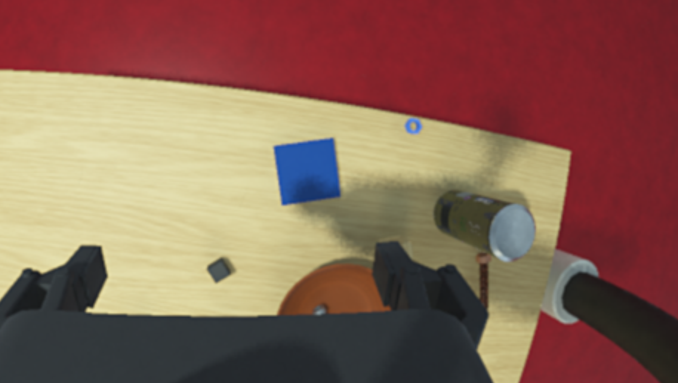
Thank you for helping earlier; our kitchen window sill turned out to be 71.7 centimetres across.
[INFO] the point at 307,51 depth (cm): 107.1
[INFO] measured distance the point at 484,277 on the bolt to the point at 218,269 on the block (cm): 31.3
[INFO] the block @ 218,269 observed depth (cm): 45.3
